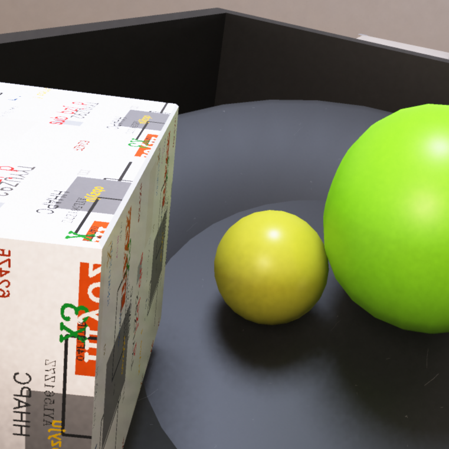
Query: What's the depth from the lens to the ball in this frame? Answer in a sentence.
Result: It's about 26.8 centimetres away.
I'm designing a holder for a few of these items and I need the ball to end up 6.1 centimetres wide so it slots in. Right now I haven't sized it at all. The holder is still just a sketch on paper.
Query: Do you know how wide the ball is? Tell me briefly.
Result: The ball: about 3.8 centimetres.
